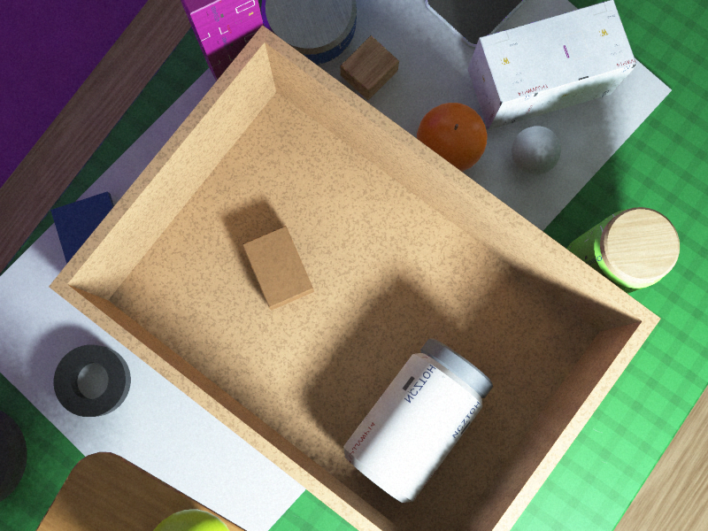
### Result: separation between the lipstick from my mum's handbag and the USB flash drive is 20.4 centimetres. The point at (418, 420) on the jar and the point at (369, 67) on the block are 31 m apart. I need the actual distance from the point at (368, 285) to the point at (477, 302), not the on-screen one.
I get 9.7 centimetres.

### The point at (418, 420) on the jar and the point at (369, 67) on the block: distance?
31 m can't be right. It looks like about 31.4 centimetres.

